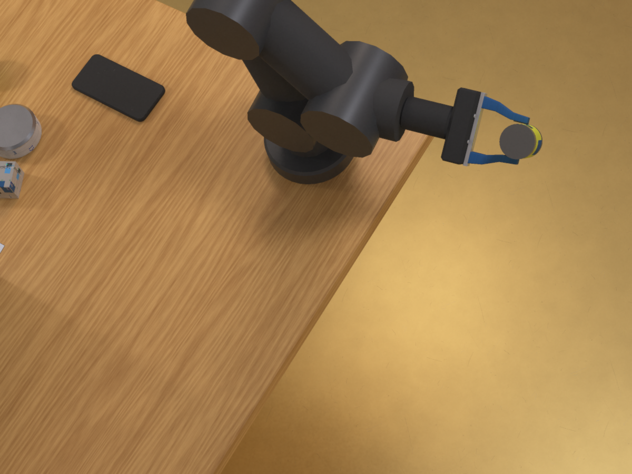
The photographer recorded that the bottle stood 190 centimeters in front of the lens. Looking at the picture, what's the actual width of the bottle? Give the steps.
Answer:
Depth: about 190.0 cm (given)
Edges: (520, 124), (520, 158)
Size in the image = 158 - 124 = 34 px
Focal length: about 1280 px
True size = depth * size in the image / focal length = 190.0 * 34 / 1280 = 5.0 cm
